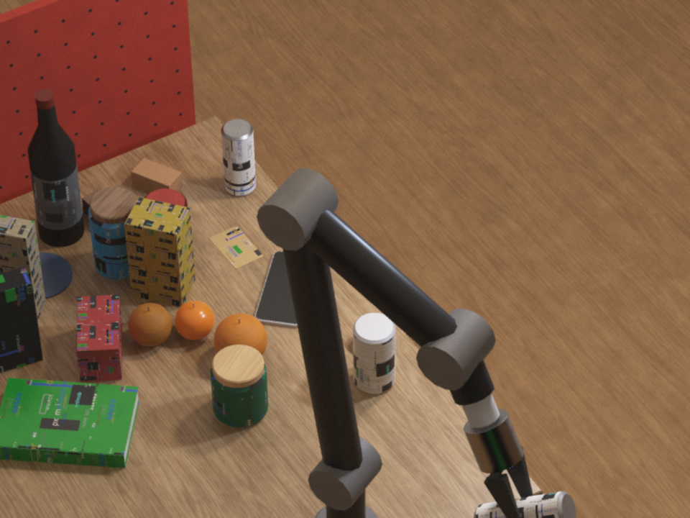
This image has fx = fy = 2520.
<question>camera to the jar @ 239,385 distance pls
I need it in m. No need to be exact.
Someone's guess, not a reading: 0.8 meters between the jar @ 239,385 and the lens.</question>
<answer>3.8 meters</answer>
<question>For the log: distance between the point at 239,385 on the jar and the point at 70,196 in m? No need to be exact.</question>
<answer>0.5 meters</answer>
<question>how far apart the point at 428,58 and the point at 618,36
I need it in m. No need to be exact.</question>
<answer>0.5 meters</answer>
